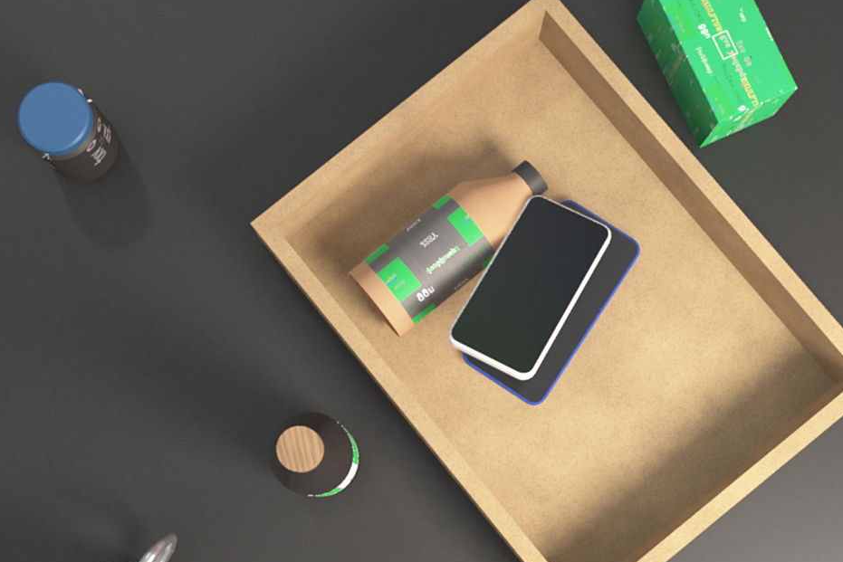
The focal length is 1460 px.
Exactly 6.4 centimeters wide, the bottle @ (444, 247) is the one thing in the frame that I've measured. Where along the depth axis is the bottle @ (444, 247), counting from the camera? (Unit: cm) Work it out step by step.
True span ≈ 6.4 cm (your figure)
Endpoints: (429, 207), (480, 271)
Apparent span = √((480 − 429)² + (271 − 207)²) = 82 px
Distance = focal length × true span / apparent span = 1460 × 6.4 / 82 = 114.0 cm
